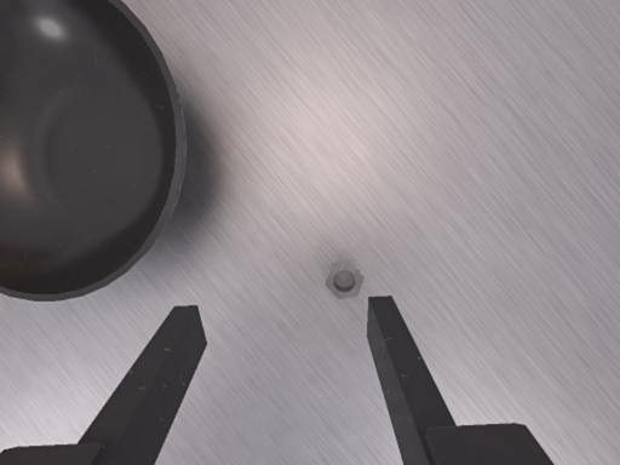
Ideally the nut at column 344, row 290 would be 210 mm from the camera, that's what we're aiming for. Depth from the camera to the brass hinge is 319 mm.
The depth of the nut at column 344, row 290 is 127 mm.
